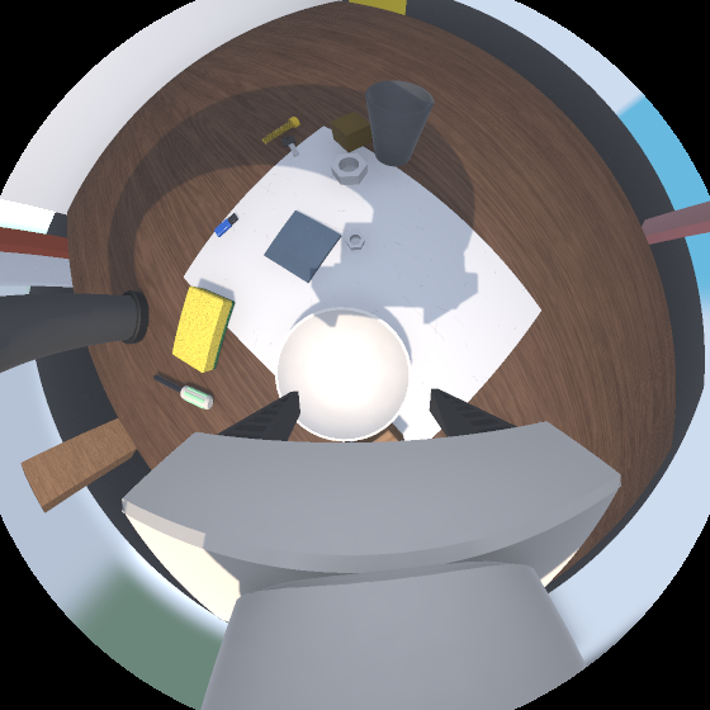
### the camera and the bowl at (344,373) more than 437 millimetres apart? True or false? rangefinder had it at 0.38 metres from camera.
false

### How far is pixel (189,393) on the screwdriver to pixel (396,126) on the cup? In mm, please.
~558 millimetres

